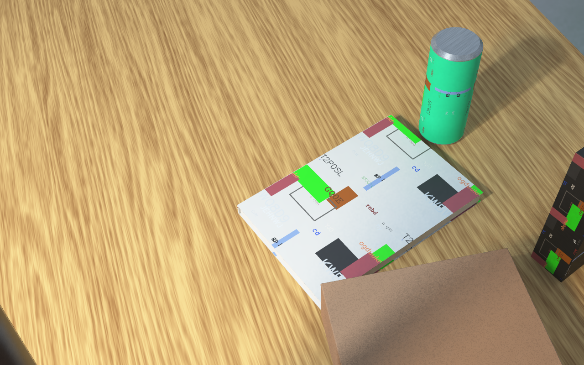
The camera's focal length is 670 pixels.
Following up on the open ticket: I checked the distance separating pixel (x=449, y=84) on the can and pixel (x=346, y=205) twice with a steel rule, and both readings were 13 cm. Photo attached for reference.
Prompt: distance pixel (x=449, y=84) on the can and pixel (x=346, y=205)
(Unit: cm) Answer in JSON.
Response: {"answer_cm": 13}

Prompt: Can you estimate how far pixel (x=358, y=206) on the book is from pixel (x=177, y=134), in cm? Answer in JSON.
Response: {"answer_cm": 19.2}

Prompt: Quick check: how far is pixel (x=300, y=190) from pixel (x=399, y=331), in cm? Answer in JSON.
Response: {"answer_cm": 16.7}

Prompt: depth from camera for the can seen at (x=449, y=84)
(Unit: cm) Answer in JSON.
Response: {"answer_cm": 54.9}

